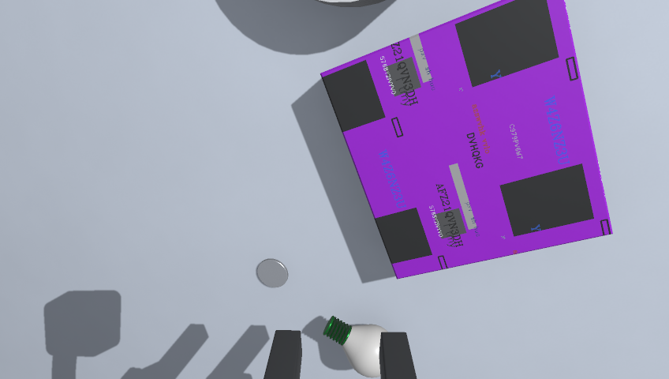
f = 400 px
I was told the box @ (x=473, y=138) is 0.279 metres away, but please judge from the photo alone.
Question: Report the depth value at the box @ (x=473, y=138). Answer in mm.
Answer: 164 mm from the camera.

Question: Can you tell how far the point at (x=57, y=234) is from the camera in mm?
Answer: Depth: 260 mm.

